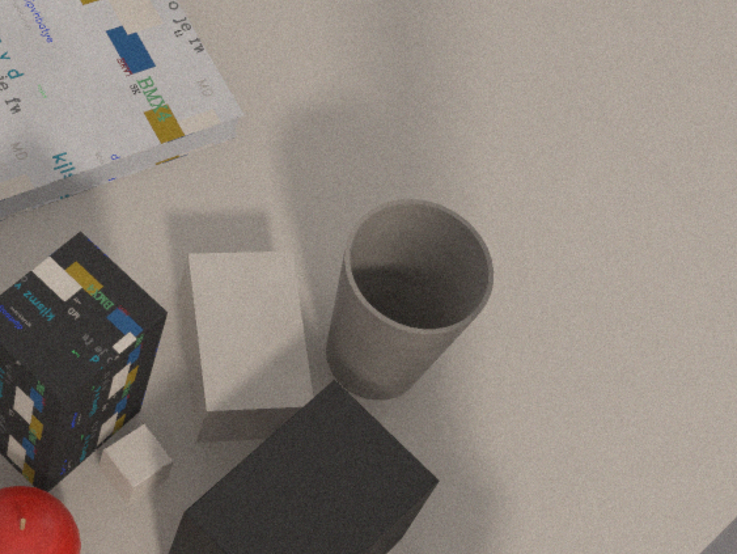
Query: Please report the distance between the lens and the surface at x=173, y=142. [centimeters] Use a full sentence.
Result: The distance between the lens and the surface at x=173, y=142 is 116.1 centimetres.
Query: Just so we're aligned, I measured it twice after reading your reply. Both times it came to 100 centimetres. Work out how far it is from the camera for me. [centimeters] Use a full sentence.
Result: The surface at x=173, y=142 has a depth from the camera of 100 centimetres.
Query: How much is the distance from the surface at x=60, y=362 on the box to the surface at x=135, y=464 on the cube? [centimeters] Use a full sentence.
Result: The Euclidean distance from the surface at x=60, y=362 on the box to the surface at x=135, y=464 on the cube measures 9.6 centimetres.
